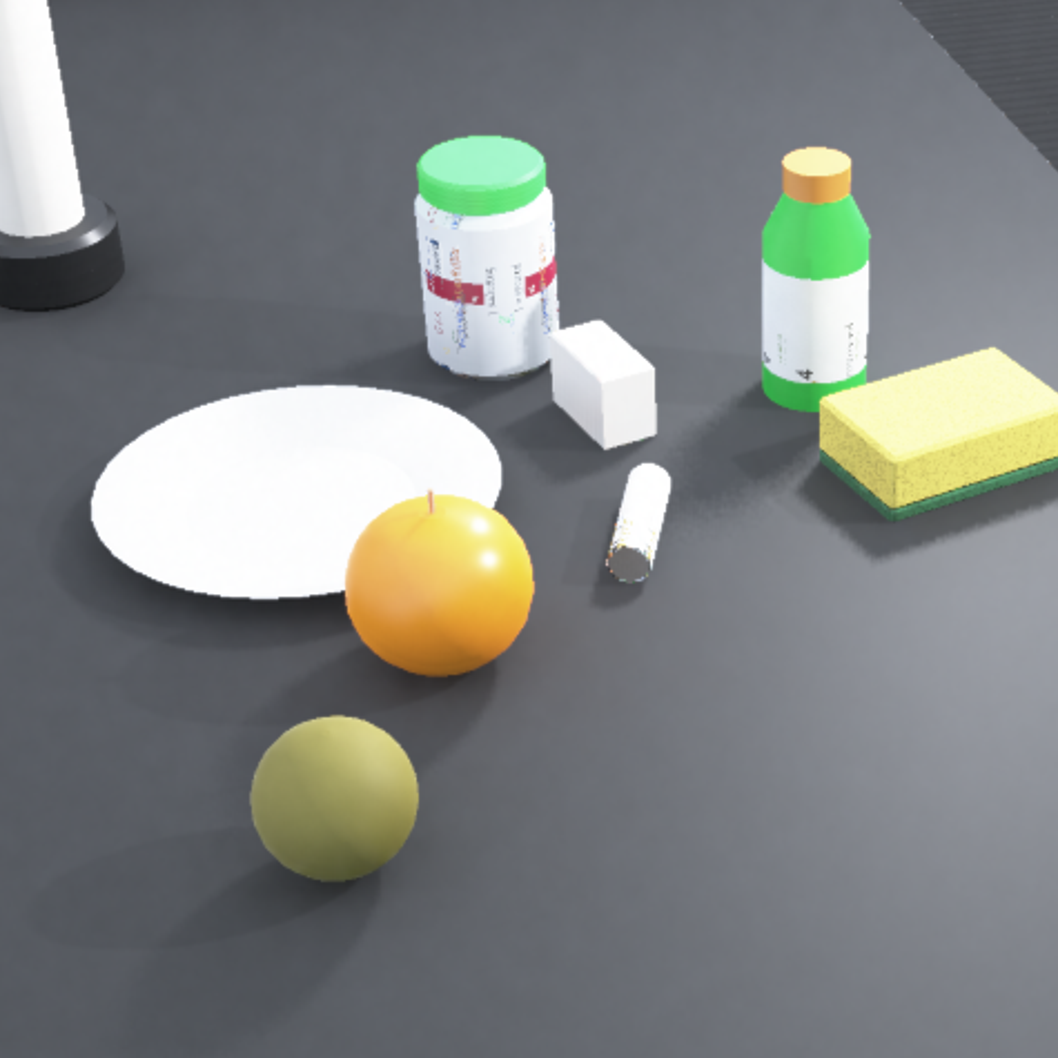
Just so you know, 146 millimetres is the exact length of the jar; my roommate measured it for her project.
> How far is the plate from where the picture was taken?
1373 millimetres
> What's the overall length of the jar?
146 millimetres
